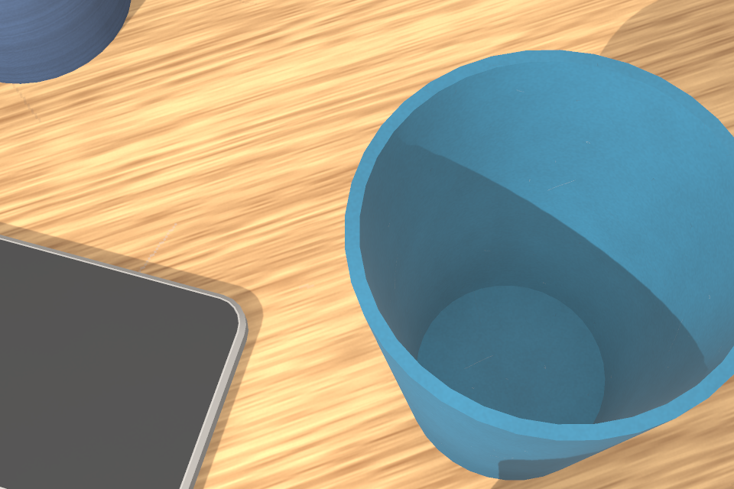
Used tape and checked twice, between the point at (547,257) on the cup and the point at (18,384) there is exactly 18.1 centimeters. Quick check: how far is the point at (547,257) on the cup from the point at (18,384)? It's 18.1 centimeters, as stated.
